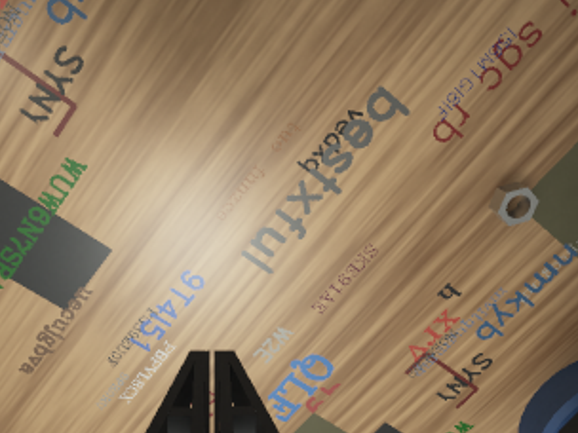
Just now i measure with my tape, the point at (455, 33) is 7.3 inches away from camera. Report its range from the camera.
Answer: 7.3 inches
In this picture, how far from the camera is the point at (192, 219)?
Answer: 7.6 inches
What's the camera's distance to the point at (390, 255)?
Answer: 8.3 inches
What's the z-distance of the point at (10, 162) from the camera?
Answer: 6.9 inches
